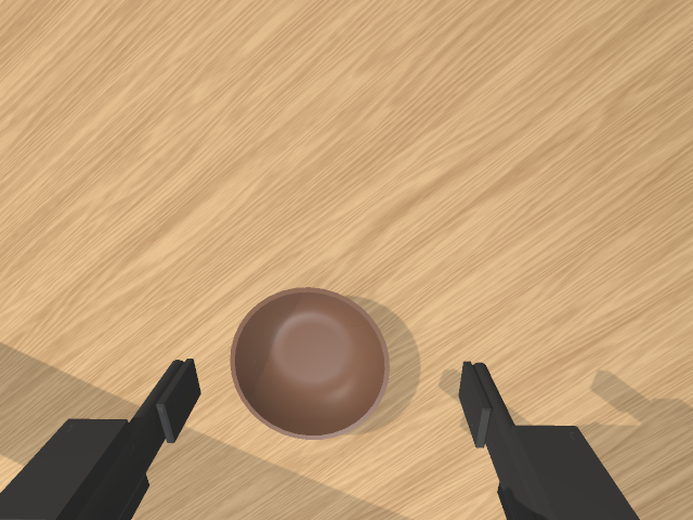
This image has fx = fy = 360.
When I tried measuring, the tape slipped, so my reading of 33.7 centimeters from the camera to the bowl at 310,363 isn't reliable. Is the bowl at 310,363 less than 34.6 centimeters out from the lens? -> yep
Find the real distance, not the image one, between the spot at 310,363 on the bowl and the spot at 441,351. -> 8.7 centimeters
